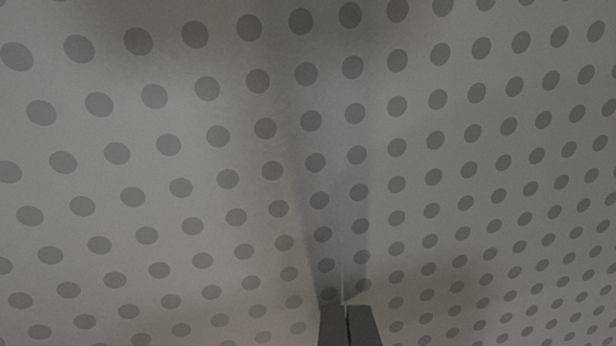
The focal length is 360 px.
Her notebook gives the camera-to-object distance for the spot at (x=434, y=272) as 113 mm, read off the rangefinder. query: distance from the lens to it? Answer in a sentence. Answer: It's 113 mm away.
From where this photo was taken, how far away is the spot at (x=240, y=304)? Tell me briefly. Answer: Depth: 101 mm.
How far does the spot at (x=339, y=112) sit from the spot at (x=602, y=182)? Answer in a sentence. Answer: It comes to 92 mm.
